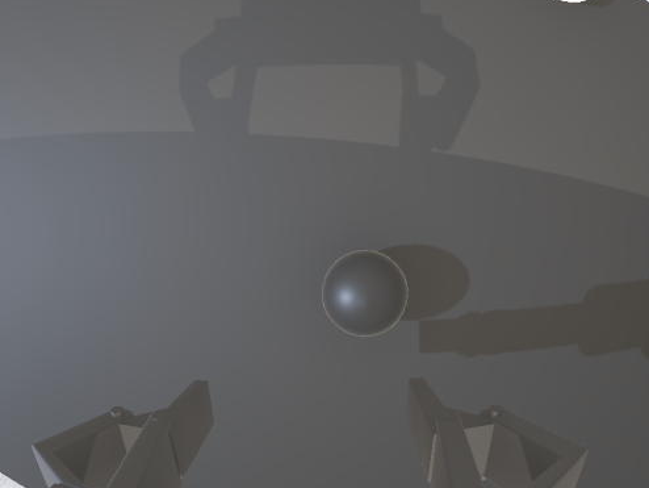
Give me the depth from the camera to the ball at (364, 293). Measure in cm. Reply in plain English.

In camera coordinates, the ball at (364, 293) has a depth of 16 centimetres.

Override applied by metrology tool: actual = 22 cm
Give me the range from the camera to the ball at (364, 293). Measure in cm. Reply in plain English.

The ball at (364, 293) sits 22 centimetres from the camera.

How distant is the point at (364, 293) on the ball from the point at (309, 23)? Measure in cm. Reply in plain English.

The 3D distance between the point at (364, 293) on the ball and the point at (309, 23) comes to 21.3 centimetres.

